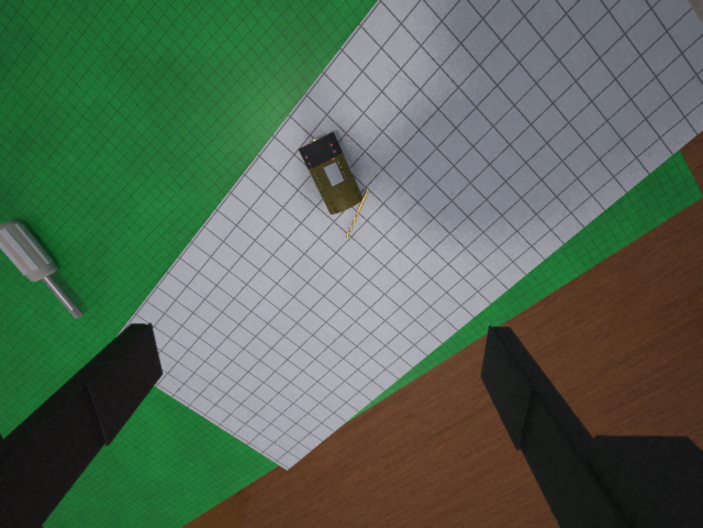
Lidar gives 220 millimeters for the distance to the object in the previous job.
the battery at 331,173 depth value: 299 millimeters.
